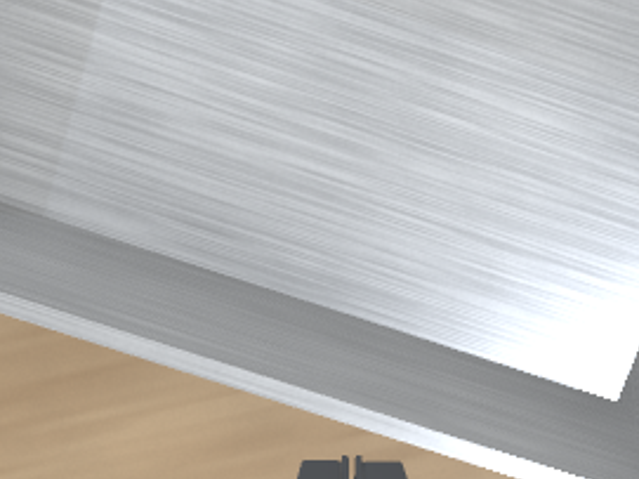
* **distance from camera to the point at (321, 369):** 179 mm
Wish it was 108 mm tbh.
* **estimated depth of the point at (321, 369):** 179 mm
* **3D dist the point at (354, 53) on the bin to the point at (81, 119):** 59 mm
